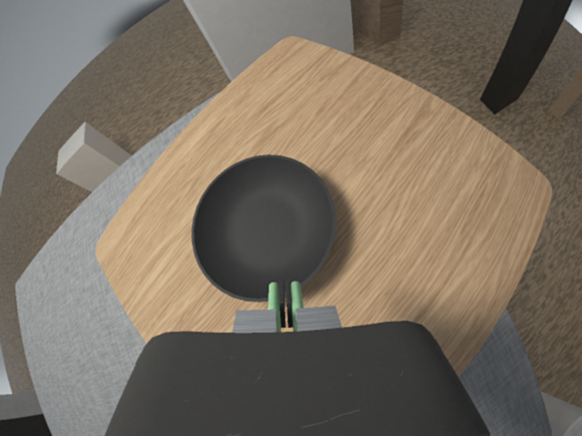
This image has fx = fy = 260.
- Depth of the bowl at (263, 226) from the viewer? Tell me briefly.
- 9.9in.
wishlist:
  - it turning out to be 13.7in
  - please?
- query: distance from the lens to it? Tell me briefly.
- About 9.9in from the camera.
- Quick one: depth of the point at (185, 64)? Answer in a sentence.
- The point at (185, 64) sits about 74.6in away.
